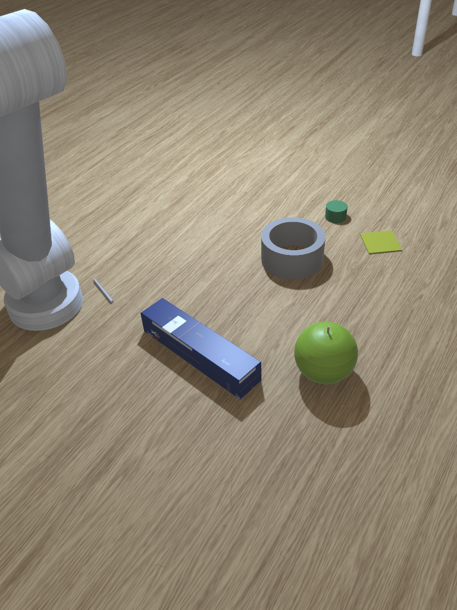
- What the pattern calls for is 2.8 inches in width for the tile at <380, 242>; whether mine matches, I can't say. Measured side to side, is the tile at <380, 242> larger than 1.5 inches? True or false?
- true
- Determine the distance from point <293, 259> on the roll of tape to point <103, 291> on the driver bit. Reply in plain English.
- Straight-line distance, point <293, 259> on the roll of tape to point <103, 291> on the driver bit: 11.8 inches.
